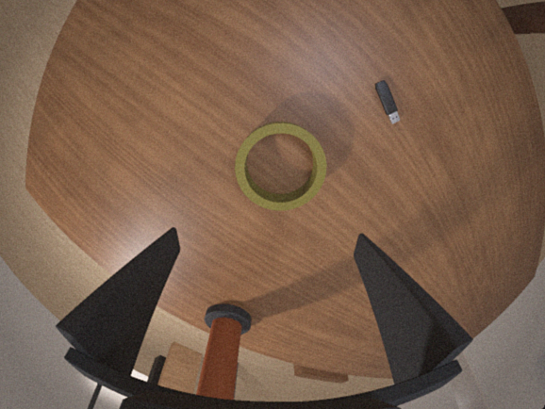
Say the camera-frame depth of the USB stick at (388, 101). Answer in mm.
199 millimeters
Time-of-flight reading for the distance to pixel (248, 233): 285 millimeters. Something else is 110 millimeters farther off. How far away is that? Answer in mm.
395 millimeters
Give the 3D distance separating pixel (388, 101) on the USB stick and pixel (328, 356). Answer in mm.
595 millimeters
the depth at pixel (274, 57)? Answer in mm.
189 millimeters
